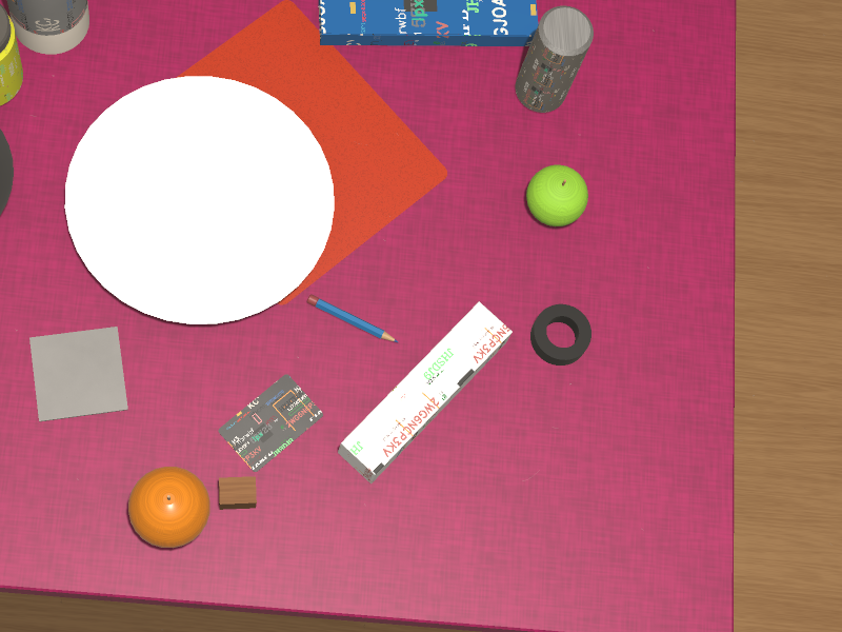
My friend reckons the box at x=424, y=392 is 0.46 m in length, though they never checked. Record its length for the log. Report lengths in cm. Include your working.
Depth ≈ 161.6 cm
Endpoints: (352, 467), (496, 317)
Size in the image = √((496 - 352)² + (467 - 317)²) = 208 px
Focal length ≈ 1730 px
Real size = depth · size in the image / focal length = 161.6 · 208 / 1730 = 19.4 cm
